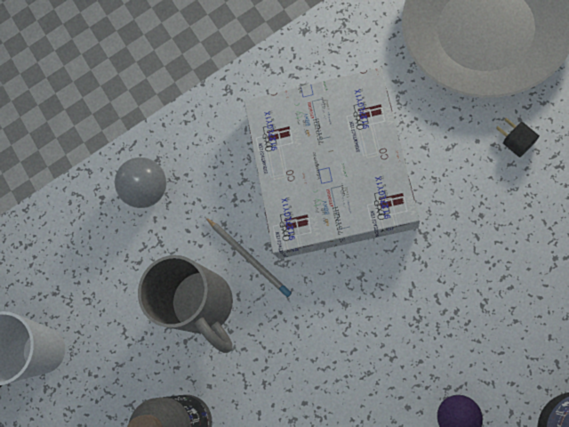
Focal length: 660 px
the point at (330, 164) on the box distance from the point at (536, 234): 22.5 centimeters.
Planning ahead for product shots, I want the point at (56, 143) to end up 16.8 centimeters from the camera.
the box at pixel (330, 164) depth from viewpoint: 69.8 centimeters.
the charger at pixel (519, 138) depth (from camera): 68.7 centimeters.
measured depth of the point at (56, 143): 163.4 centimeters.
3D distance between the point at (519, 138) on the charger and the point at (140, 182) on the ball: 40.1 centimeters.
